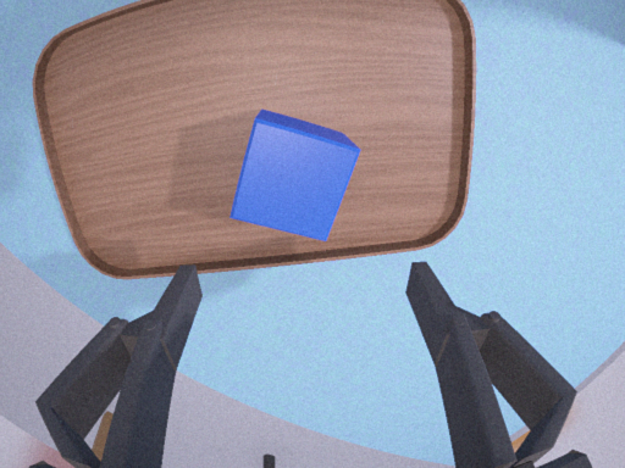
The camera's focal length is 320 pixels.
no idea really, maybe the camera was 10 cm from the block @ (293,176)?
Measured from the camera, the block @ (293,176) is 12.6 cm away.
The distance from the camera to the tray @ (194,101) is 14.6 cm.
